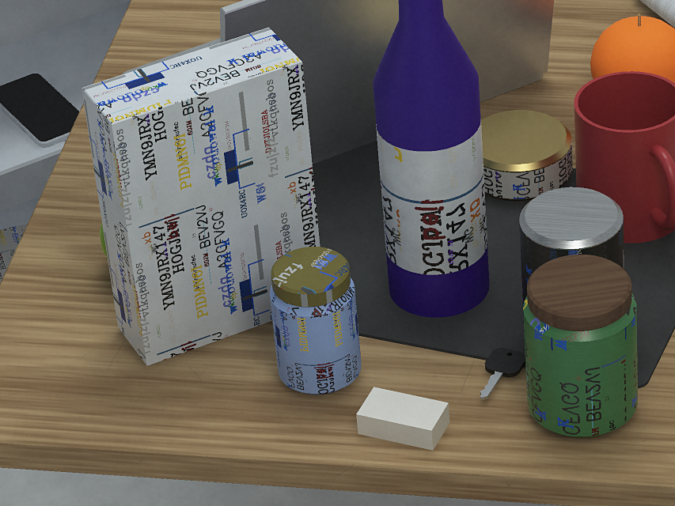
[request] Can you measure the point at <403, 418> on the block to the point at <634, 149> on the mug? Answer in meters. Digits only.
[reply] 0.29
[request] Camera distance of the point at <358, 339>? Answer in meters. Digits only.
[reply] 2.03
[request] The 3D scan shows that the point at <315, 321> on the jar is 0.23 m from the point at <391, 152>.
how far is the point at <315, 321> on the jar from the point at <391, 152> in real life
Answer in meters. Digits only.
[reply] 0.23
